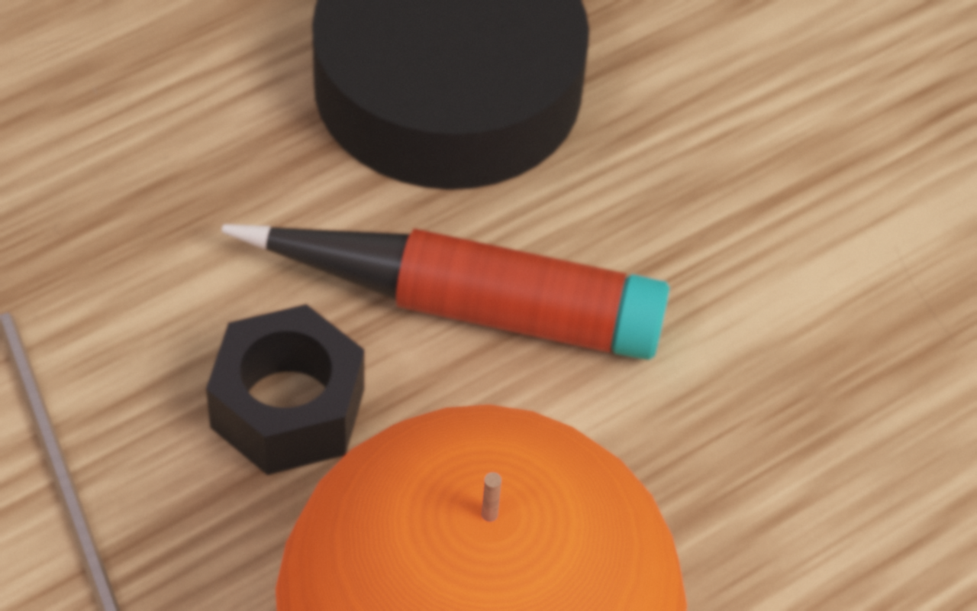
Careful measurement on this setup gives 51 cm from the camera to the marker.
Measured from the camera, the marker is 51 cm away.
